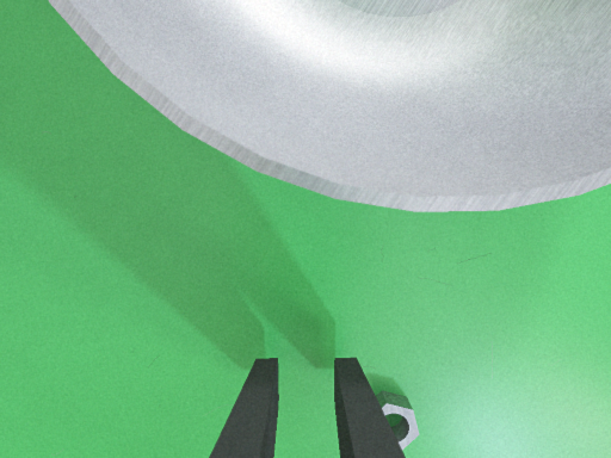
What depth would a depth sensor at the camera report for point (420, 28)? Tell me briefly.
About 4.7 inches.
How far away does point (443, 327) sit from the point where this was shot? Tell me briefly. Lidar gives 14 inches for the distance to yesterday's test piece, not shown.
Depth: 5.4 inches.
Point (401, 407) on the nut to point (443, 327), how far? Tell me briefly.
Just about 1.2 inches.
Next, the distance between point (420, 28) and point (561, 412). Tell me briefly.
The distance is about 5.5 inches.
